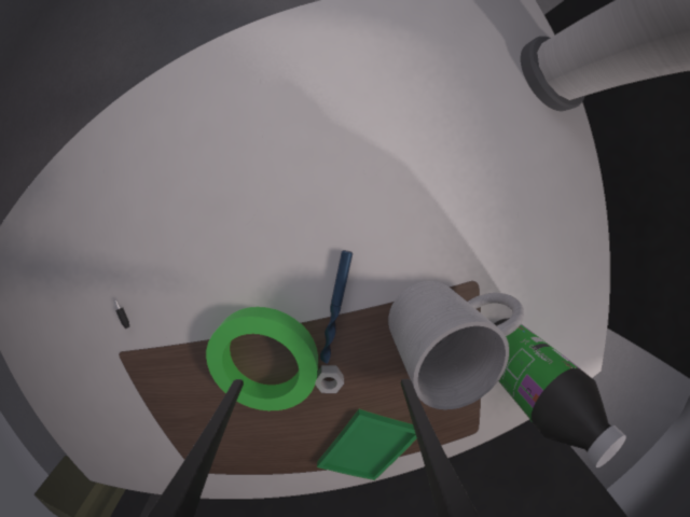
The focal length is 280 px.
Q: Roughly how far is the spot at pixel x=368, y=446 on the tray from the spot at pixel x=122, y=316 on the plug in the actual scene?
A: 33.1 cm
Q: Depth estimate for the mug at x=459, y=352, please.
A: 23.7 cm
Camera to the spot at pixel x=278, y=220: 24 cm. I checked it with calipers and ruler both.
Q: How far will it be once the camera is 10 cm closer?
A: 14 cm
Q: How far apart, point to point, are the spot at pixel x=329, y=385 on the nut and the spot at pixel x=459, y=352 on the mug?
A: 13.3 cm
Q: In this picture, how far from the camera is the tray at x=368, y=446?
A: 29.7 cm
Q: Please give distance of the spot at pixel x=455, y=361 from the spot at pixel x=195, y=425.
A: 32.3 cm
